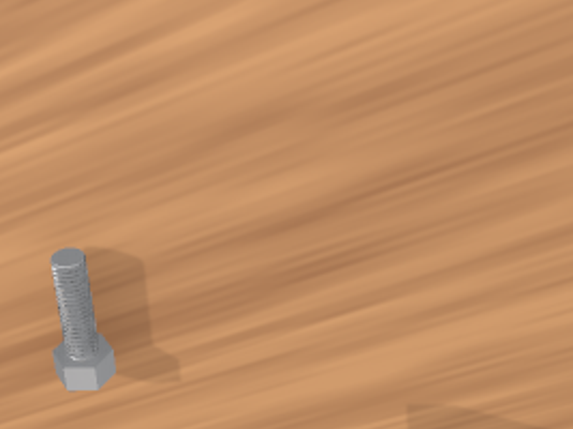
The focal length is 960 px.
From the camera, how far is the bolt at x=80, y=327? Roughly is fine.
16cm
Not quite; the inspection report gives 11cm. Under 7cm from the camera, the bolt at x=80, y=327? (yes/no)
no
